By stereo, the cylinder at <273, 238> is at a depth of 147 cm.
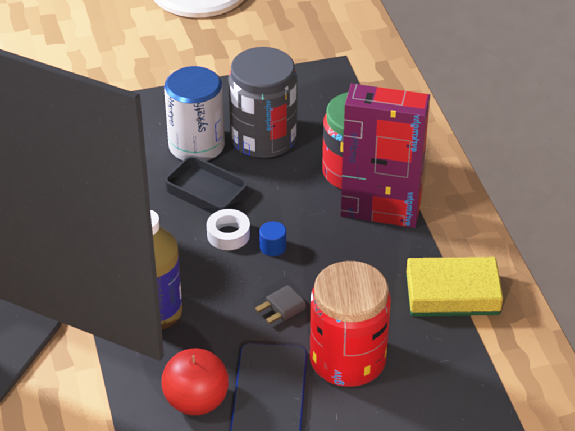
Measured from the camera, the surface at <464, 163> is 159 cm away.
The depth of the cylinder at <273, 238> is 147 cm.
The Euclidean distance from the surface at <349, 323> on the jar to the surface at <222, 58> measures 53 cm.
